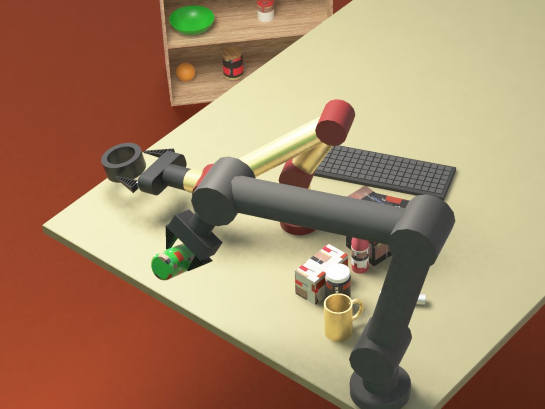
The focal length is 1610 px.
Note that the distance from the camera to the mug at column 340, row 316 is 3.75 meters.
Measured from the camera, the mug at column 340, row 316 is 3.75 meters away.
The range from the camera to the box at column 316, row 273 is 3.87 meters.
